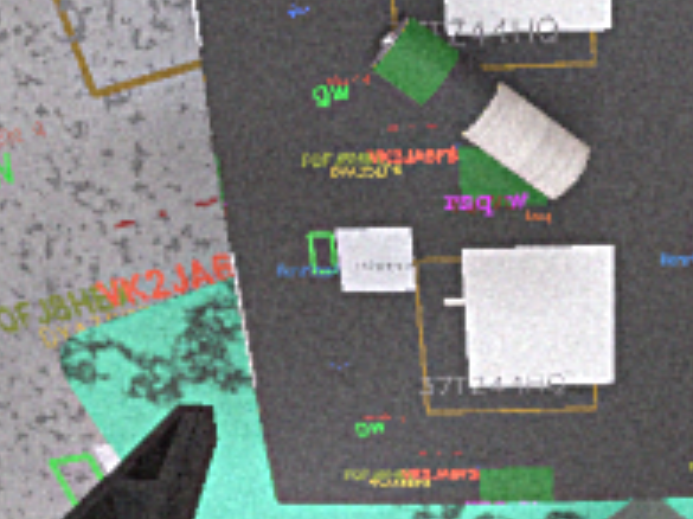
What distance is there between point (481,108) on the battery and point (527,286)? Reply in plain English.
From point (481,108) on the battery to point (527,286) it is 5.4cm.

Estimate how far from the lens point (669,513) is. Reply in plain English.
Seen from the camera, point (669,513) lies at a depth of 32.8cm.

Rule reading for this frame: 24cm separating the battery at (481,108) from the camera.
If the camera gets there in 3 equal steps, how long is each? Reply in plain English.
It works out to 8cm.

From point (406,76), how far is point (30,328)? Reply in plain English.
Straight-line distance, point (406,76) to point (30,328): 15.5cm.

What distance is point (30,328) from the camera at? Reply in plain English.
Seen from the camera, point (30,328) lies at a depth of 33.4cm.

